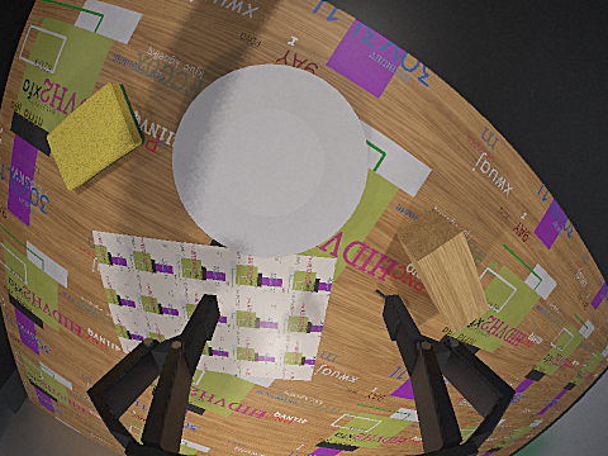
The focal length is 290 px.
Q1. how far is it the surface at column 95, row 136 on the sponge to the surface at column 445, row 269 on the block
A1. 14.3 in

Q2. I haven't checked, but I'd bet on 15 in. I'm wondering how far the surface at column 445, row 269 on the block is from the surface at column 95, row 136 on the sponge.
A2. 14.3 in

